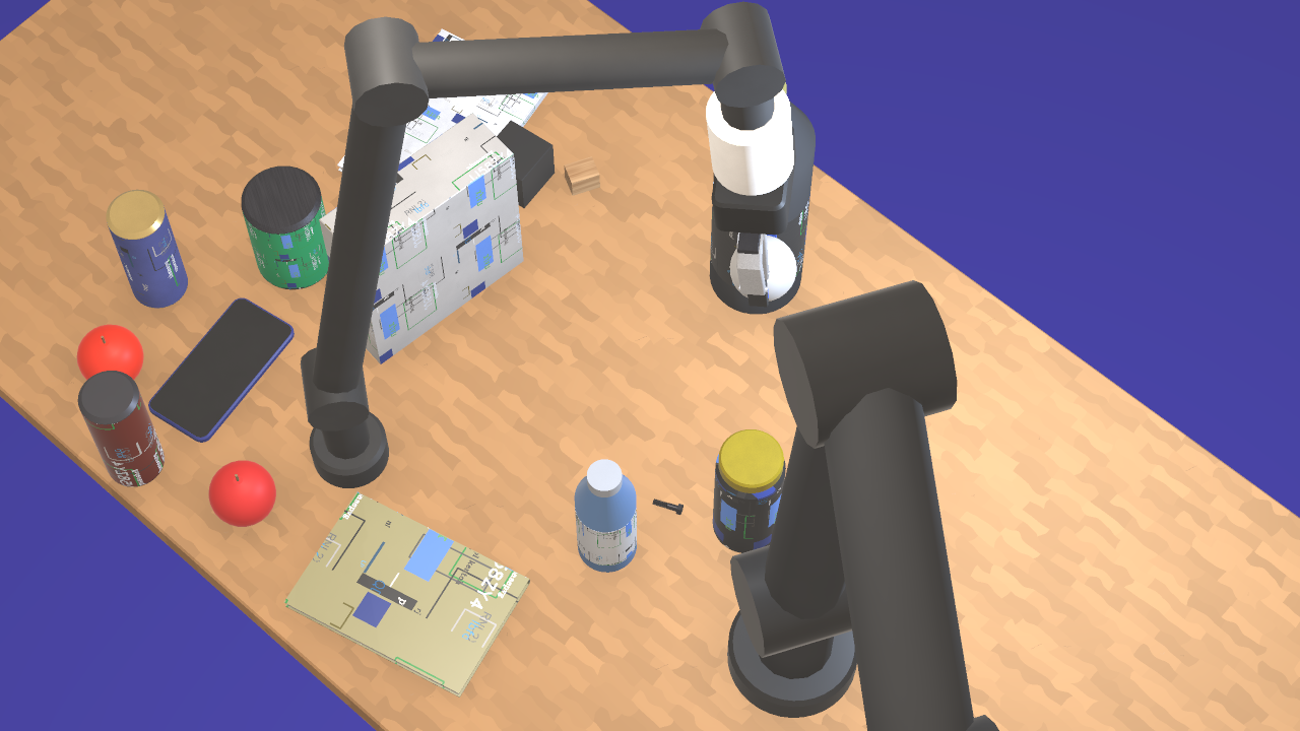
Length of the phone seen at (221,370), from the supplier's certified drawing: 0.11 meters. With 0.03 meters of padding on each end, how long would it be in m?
0.17 meters.

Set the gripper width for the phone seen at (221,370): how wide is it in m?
Around 0.05 meters.

